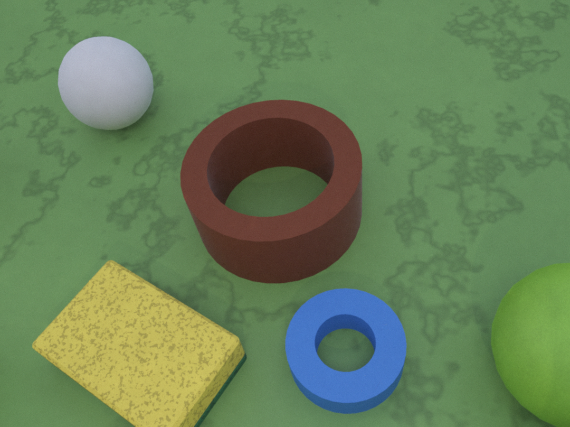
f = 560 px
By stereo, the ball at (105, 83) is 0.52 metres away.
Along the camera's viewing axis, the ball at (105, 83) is 0.52 metres out.
